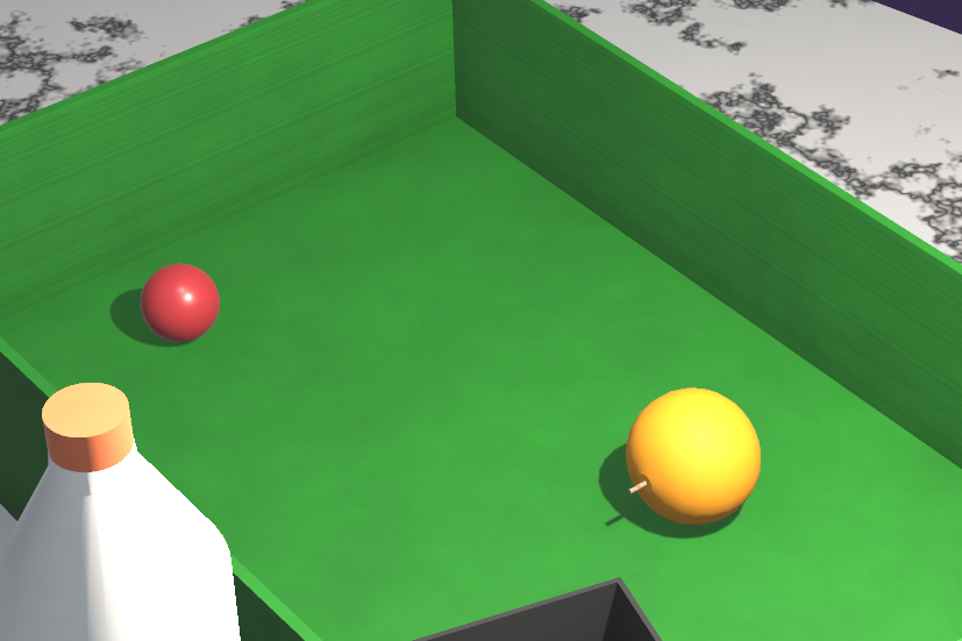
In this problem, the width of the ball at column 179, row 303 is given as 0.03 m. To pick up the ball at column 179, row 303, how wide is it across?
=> 0.03 m.
